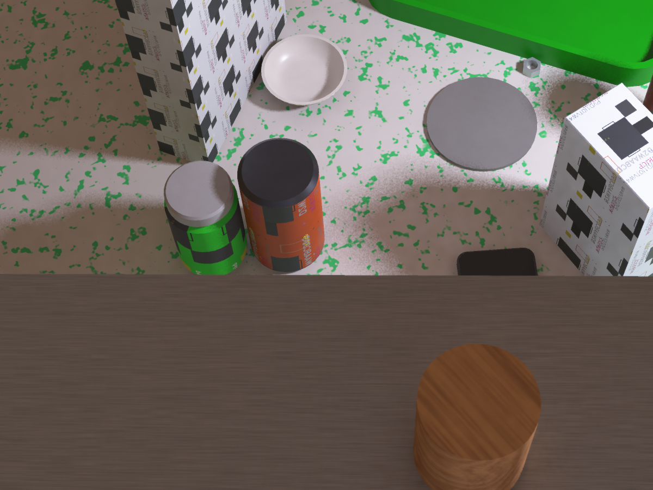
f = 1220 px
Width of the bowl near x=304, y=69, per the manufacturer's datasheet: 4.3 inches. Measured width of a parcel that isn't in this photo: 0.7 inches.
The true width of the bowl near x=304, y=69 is 4.3 inches.
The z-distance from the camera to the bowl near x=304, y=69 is 62.3 inches.
